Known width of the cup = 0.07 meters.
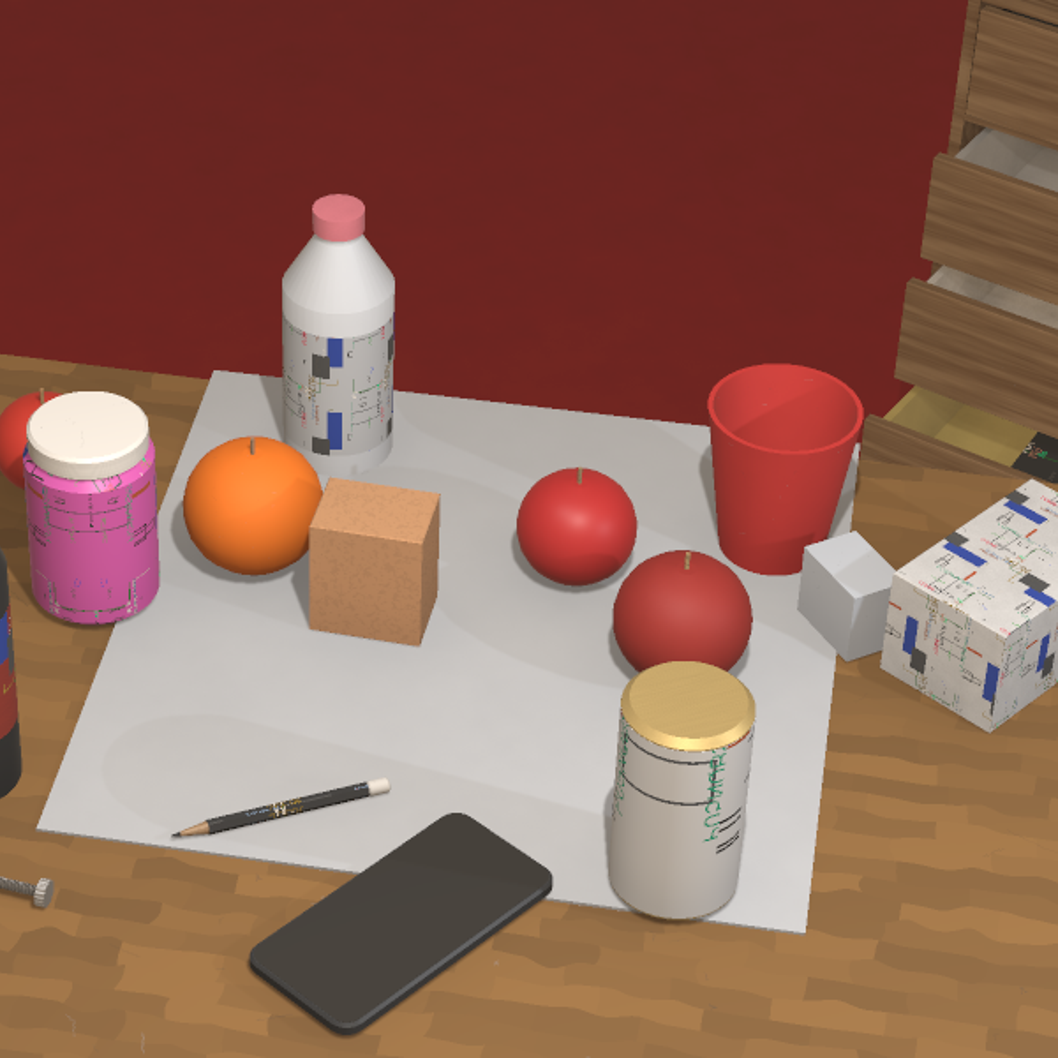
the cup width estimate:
0.07 meters.
